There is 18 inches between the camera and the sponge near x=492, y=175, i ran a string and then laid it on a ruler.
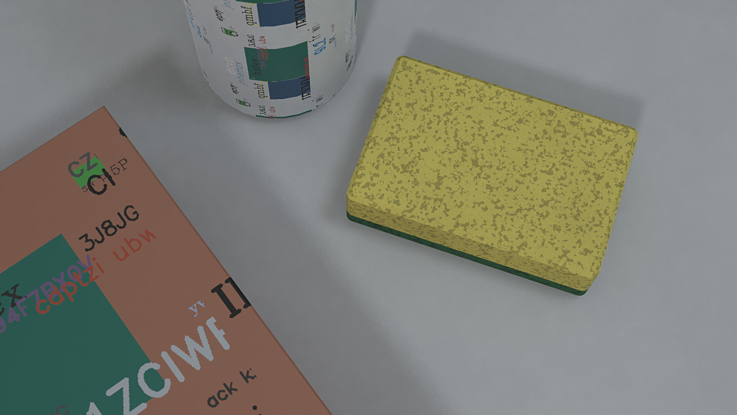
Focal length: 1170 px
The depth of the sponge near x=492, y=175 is 18 inches.
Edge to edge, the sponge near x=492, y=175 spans 2.7 inches.
